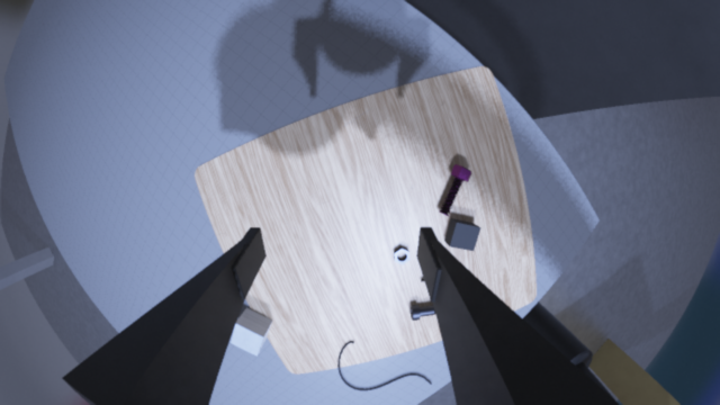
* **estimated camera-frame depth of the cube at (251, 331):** 26.3 cm.
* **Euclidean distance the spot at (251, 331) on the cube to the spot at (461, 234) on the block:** 25.6 cm.
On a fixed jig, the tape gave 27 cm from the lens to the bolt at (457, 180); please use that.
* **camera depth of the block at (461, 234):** 27.2 cm.
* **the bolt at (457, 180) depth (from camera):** 27 cm.
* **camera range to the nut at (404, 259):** 29.5 cm.
